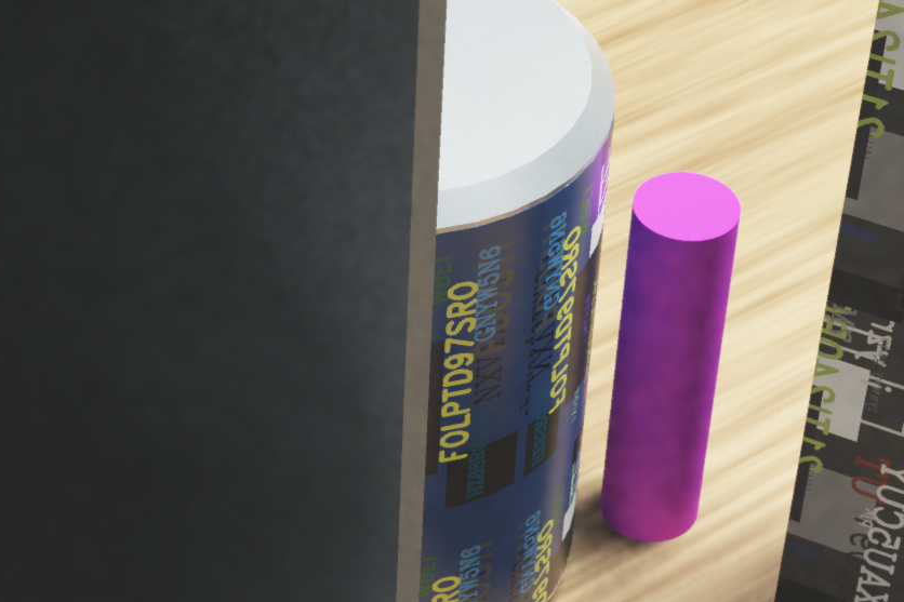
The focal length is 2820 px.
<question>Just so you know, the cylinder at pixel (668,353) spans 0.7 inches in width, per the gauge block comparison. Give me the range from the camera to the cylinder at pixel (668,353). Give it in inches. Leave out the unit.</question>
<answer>19.1</answer>
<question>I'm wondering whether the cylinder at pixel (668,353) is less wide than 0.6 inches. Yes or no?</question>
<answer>No.</answer>
